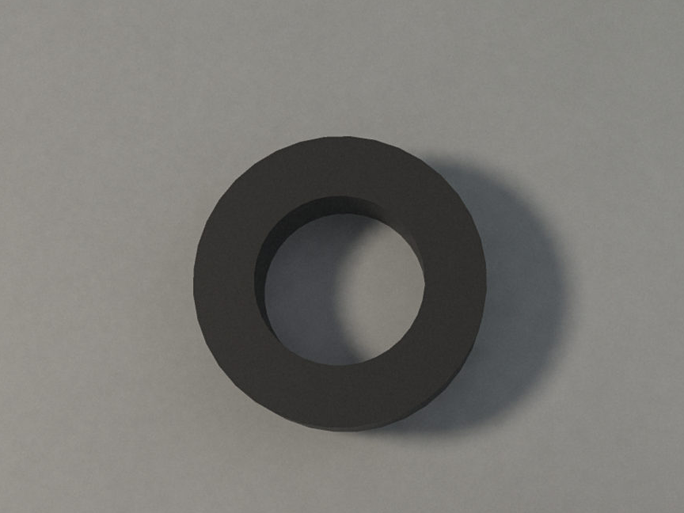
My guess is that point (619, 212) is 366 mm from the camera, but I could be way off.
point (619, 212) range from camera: 313 mm
